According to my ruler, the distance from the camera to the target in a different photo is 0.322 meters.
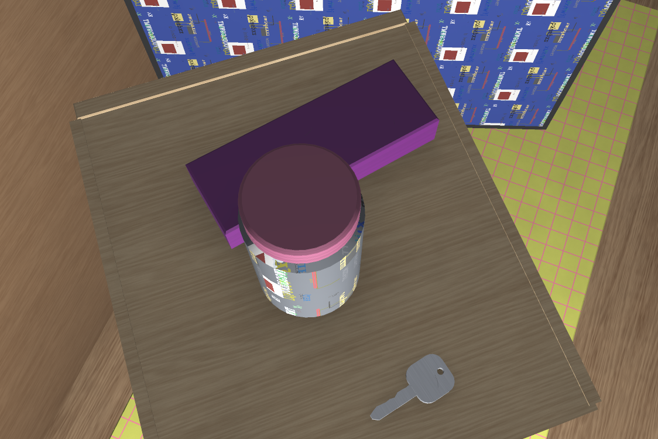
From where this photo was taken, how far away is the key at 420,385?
0.38 meters
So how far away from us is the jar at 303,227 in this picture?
0.301 meters
